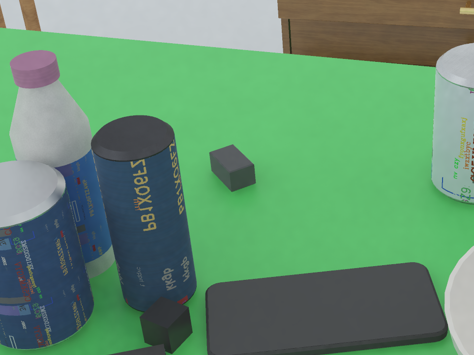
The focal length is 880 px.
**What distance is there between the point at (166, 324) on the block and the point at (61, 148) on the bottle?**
137 mm

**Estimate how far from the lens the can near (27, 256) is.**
547 mm

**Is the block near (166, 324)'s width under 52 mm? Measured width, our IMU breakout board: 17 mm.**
Yep

